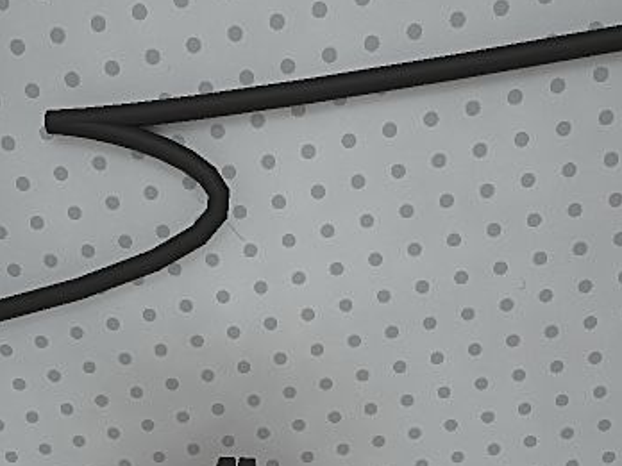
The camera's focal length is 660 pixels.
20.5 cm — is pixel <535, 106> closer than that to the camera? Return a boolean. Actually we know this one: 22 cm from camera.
False

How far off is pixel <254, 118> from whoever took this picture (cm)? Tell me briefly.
The camera is 21.8 cm from pixel <254, 118>.

